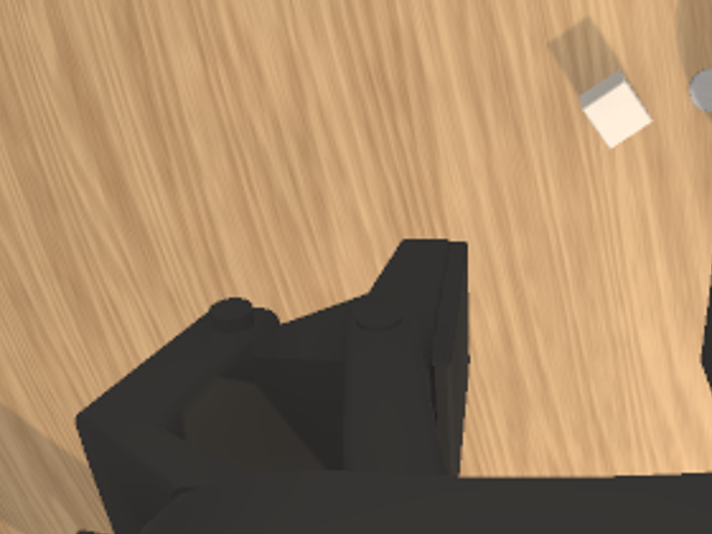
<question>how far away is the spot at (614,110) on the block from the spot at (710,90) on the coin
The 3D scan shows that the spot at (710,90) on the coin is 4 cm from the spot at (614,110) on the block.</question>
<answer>4 cm.</answer>
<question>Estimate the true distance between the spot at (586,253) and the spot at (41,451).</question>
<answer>Roughly 30 cm.</answer>
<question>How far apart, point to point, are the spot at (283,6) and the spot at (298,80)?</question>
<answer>Roughly 3 cm.</answer>
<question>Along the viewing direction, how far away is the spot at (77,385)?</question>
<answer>Roughly 37 cm.</answer>
